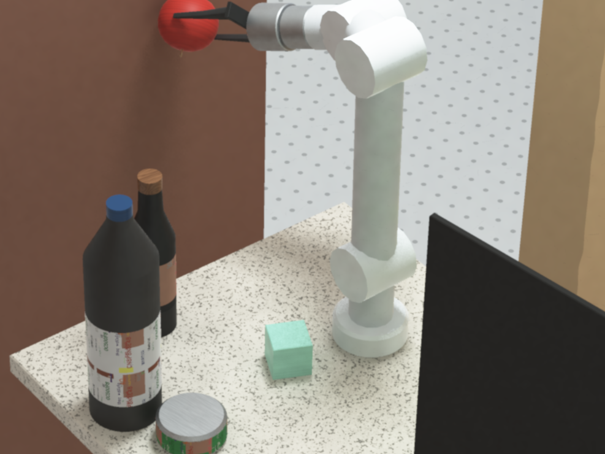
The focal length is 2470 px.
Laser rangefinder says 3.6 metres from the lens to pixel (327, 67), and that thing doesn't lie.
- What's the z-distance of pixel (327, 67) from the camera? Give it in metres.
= 3.6
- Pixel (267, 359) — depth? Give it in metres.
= 2.25
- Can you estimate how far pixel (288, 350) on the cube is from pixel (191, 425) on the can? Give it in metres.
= 0.12
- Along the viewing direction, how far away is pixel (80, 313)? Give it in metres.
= 2.5
